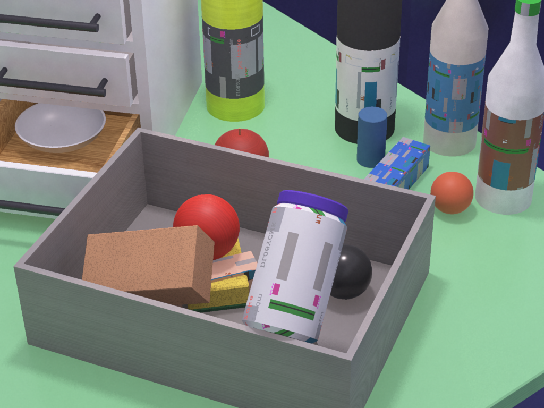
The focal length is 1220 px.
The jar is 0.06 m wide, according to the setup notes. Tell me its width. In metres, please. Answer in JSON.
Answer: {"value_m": 0.06}
